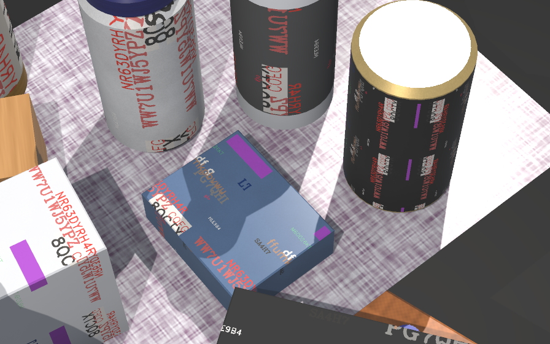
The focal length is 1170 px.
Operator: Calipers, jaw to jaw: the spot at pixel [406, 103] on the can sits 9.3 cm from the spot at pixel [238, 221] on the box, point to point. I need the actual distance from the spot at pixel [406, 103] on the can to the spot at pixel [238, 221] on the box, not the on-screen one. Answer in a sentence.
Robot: That's given as 9.3 cm.
